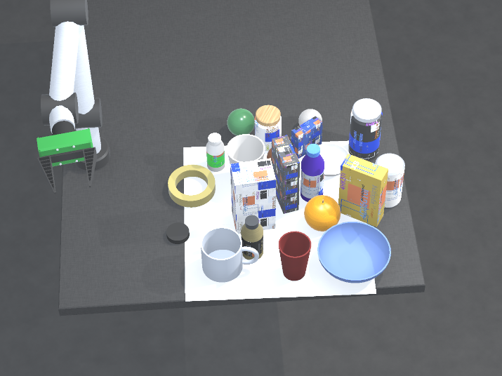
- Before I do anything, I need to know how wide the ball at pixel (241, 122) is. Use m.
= 0.06
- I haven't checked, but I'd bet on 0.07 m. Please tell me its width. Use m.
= 0.06
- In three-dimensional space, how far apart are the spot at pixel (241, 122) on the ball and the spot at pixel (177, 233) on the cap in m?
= 0.33
